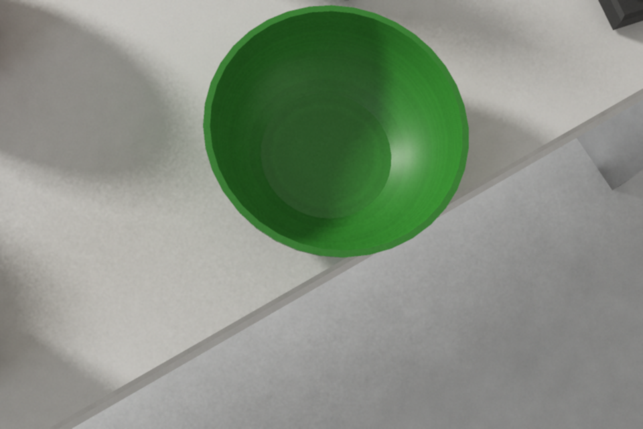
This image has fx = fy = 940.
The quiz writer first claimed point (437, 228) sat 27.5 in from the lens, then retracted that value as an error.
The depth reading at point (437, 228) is 45.5 in.
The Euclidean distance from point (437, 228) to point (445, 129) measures 28.7 in.
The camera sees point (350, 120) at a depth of 17.9 in.
